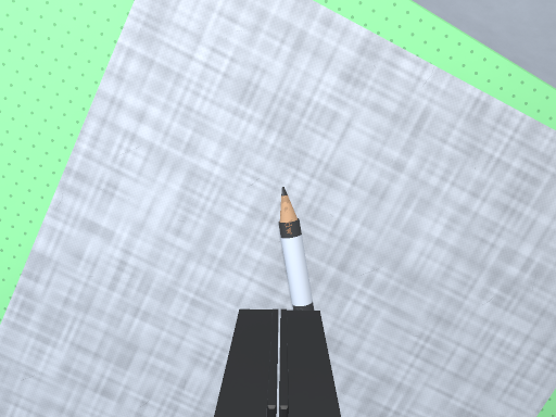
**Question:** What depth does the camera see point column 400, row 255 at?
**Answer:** Close to 9.6 in.

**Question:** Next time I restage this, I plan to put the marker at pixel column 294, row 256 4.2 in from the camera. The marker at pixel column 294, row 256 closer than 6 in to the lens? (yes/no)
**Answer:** no

